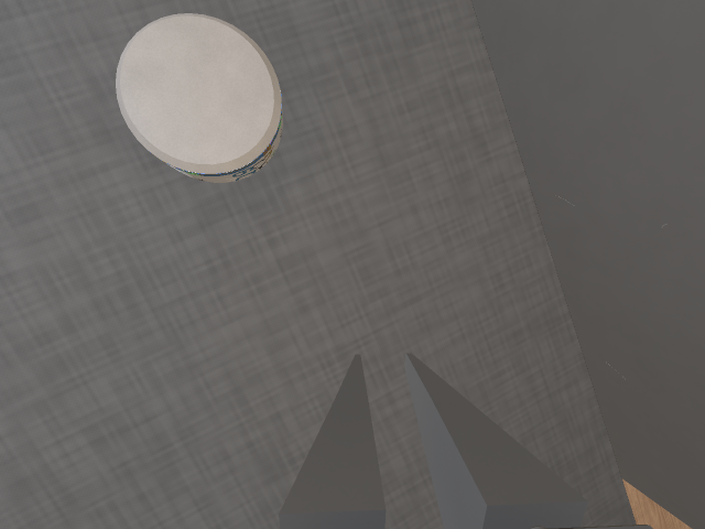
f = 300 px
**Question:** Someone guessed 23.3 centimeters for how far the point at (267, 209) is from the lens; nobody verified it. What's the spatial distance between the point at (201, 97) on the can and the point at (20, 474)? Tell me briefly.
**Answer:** That's roughly 25.8 centimeters.

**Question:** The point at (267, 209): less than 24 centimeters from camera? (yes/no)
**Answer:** yes

